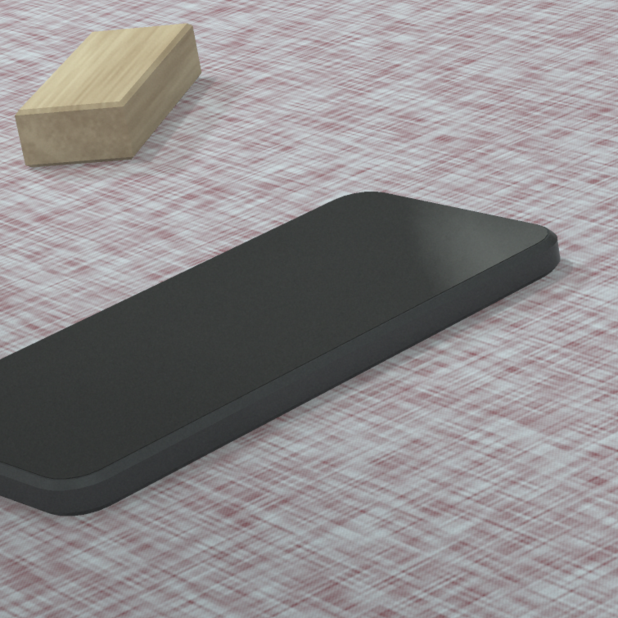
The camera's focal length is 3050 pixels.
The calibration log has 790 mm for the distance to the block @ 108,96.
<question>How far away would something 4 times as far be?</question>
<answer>3160 mm</answer>
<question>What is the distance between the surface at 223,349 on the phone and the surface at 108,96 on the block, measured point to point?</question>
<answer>168 mm</answer>
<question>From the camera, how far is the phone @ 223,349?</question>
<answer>638 mm</answer>
